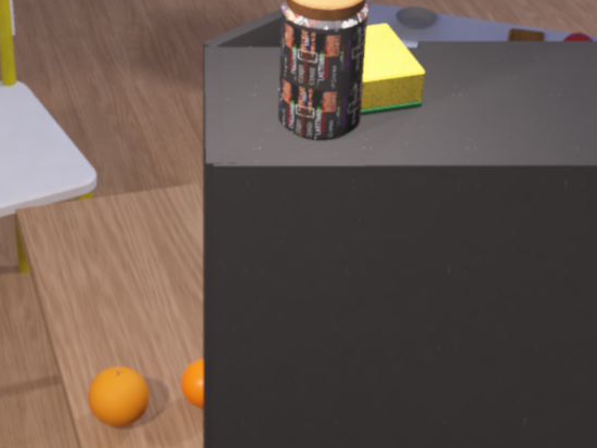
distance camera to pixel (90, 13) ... 422 cm
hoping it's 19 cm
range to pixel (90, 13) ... 422 cm
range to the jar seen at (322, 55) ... 137 cm
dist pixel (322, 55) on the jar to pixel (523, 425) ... 48 cm
